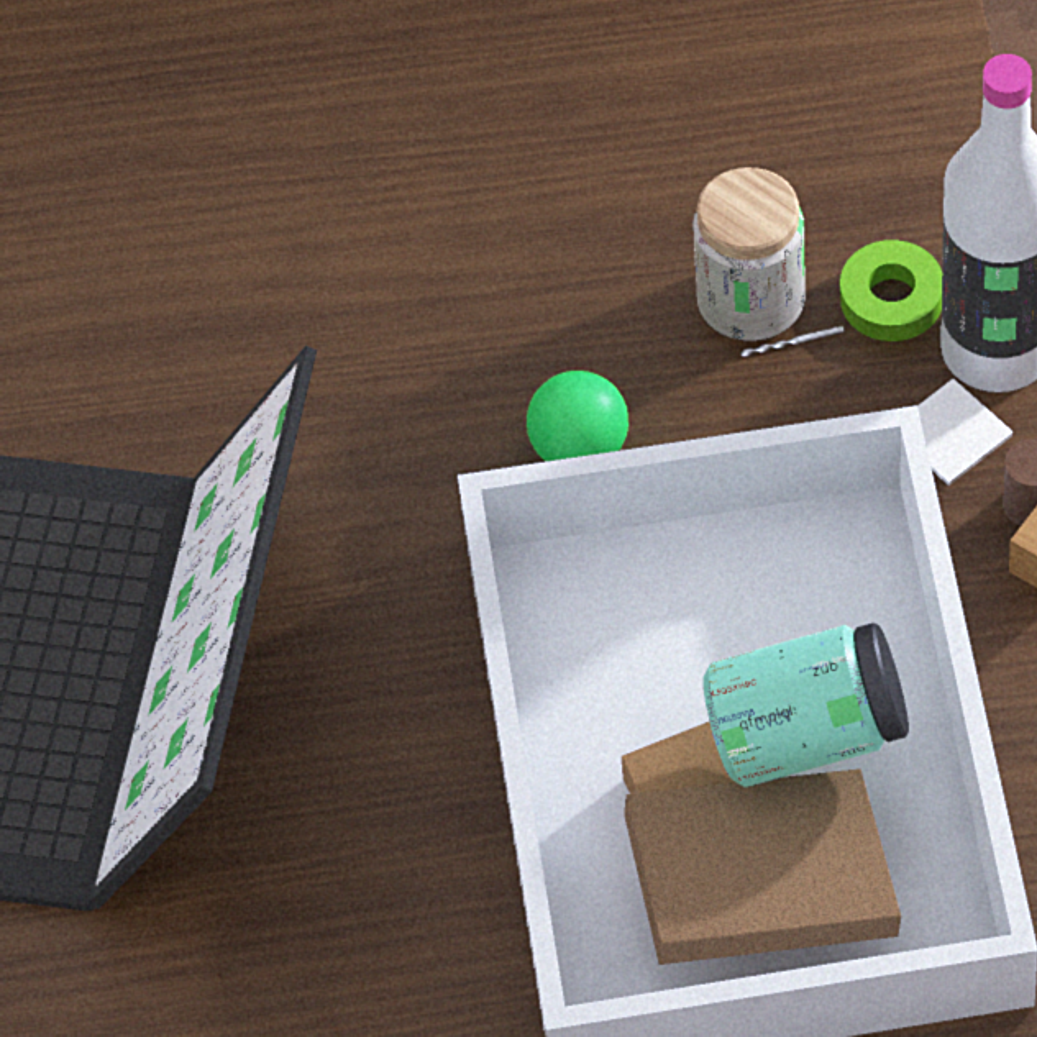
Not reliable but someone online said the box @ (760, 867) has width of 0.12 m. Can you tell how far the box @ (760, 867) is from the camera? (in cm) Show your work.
Actual span ~ 15.1 cm
Endpoints: (640, 880), (881, 851)
Span in pixels = sqrt((881 - 640)**2 + (880 - 851)**2) = 243 px
Focal length ~ 4980 px
Distance = focal length * actual span / span in pixels = 4980 * 15.1 / 243 = 309.5 cm
